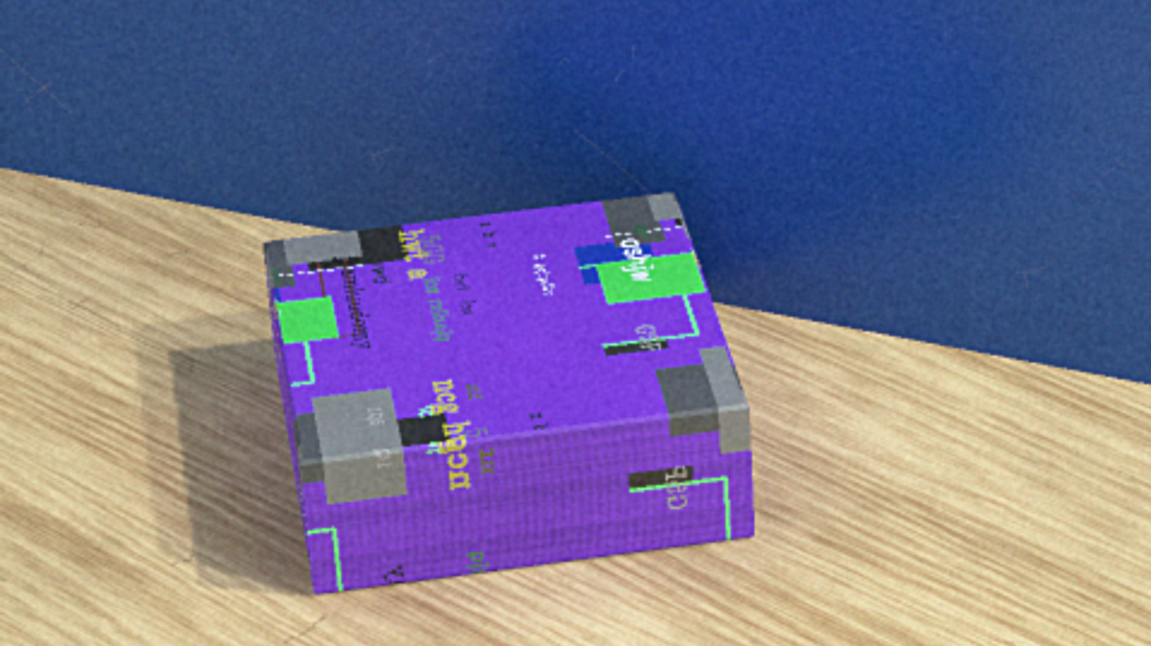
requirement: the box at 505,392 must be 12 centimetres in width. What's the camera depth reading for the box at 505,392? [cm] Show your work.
True size ~ 8.9 cm
Edge pixels: (288, 418), (731, 360)
Size in the image = sqrt((731 - 288)**2 + (418 - 360)**2) = 447 px
Focal length ~ 4140 px
Distance = focal length * true size / size in the image = 4140 * 8.9 / 447 = 82.4 cm
